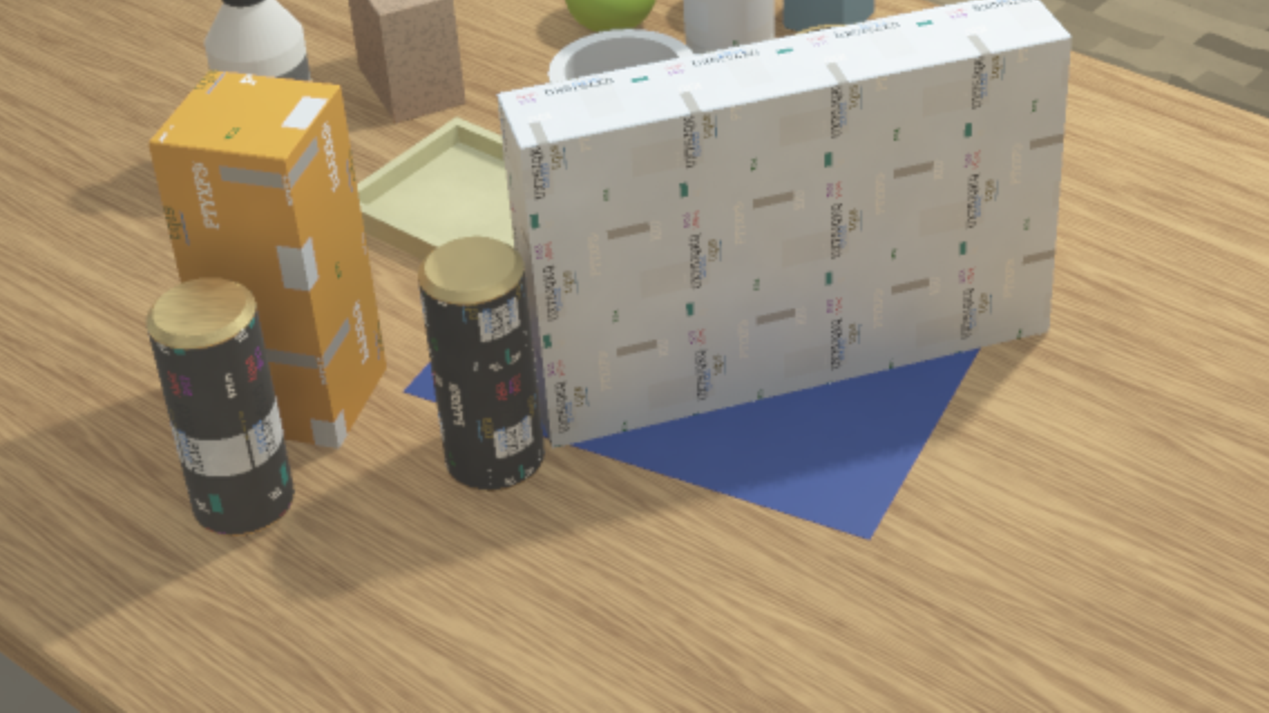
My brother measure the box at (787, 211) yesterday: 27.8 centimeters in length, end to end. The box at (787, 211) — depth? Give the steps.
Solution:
True span = 27.8 cm (as stated)
Edges: (526, 270), (1059, 166)
Span in the image = sqrt((1059 - 526)^2 + (270 - 166)^2) = 543 px
Focal length: about 2070 px
Distance from the camera = focal length * true span / span in the image = 2070 * 27.8 / 543 = 106.0 cm
